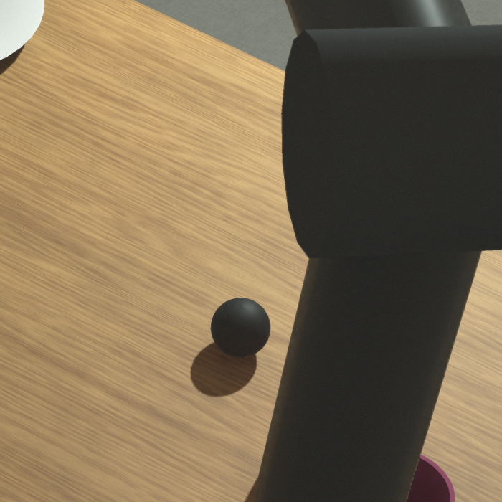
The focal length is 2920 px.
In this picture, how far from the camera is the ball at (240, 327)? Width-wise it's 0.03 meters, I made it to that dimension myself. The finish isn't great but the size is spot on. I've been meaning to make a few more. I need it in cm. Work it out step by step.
True span: about 3.0 cm, as given
Edges: (211, 327), (270, 327)
Span in pixels = 270 - 211 = 59 px
Depth = focal length * true span / span in pixels = 2920 * 3.0 / 59 = 148.5 cm
